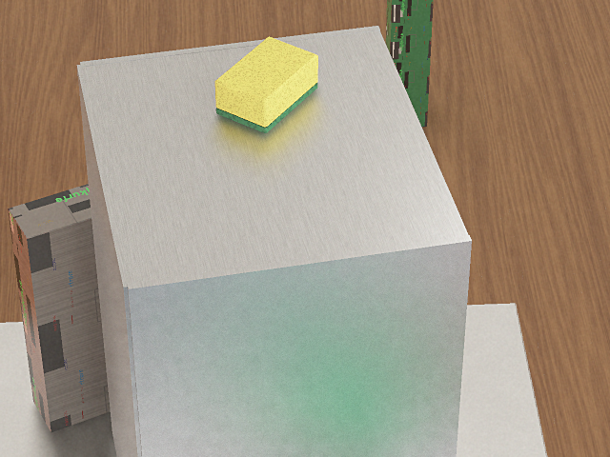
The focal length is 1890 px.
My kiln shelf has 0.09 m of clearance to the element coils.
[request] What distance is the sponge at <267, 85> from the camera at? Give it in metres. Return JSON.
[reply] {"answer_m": 1.68}
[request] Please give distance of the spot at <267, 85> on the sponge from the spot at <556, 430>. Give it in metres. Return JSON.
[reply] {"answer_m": 1.71}
